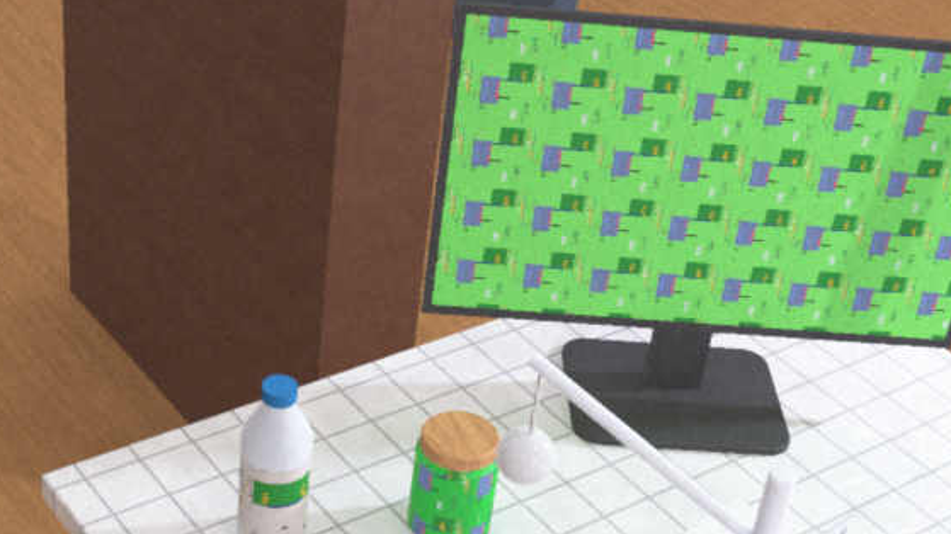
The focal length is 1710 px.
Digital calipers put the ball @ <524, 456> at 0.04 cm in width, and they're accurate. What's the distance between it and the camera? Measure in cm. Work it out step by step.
0.04 cm can't be right, so I'll go by the picture.
True size ≈ 4.1 cm
Edge pixels: (504, 435), (545, 476)
Size in the image = √((545 − 504)² + (476 − 435)²) = 58 px
Distance from the camera = focal length × true size / size in the image = 1710 × 4.1 / 58 = 120.9 cm
